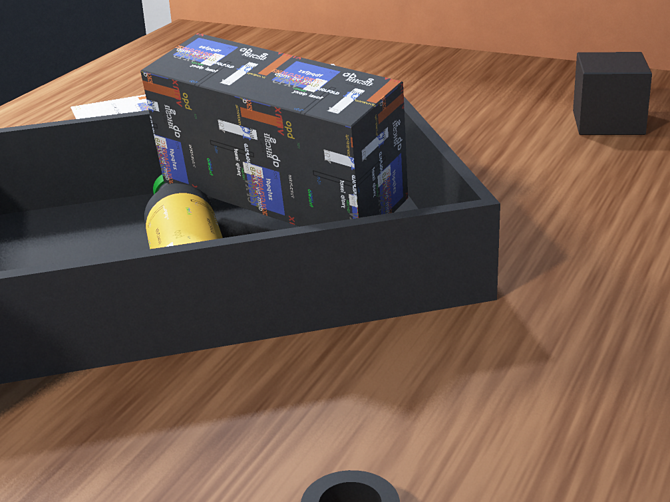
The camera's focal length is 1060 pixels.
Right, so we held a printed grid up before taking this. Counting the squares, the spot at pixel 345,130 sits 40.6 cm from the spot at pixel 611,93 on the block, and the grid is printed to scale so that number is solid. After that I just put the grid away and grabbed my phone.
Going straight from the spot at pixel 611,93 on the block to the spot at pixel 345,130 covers 40.6 cm.
